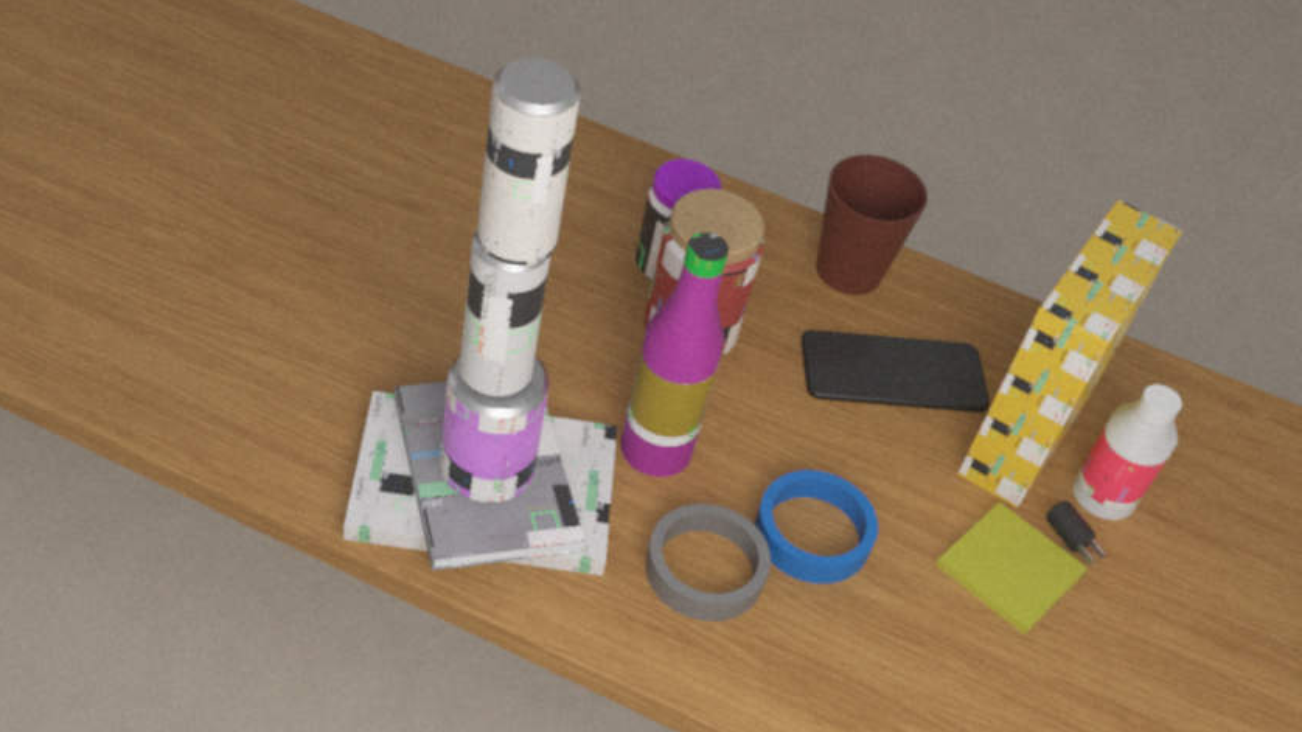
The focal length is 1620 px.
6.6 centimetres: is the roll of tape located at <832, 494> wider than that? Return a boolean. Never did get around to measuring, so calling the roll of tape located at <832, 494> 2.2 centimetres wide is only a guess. True
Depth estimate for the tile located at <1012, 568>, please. 129.4 centimetres
